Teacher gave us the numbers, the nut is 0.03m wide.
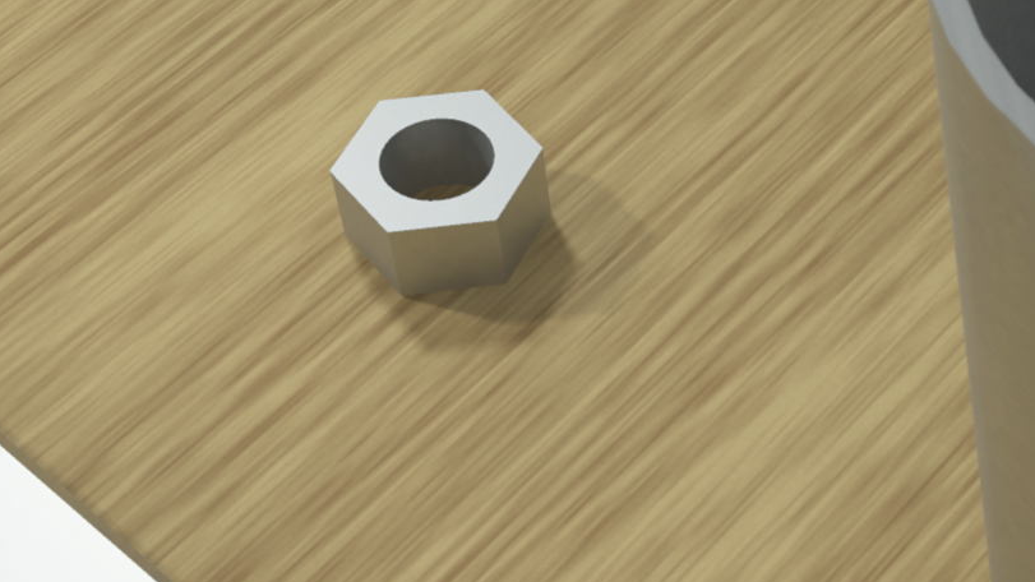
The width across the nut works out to 0.03m.
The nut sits 0.363m from the camera.
